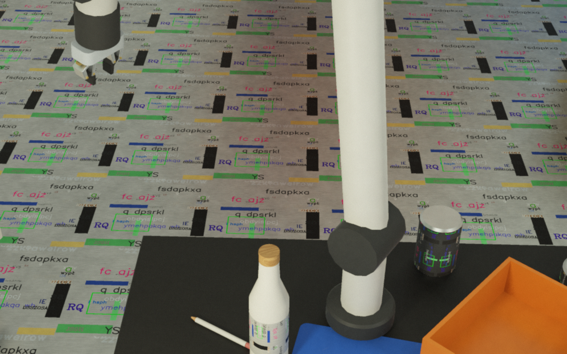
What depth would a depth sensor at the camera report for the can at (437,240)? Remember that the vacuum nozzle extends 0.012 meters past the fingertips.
1.43 meters
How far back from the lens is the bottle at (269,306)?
1.21 meters
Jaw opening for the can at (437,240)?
0.07 meters
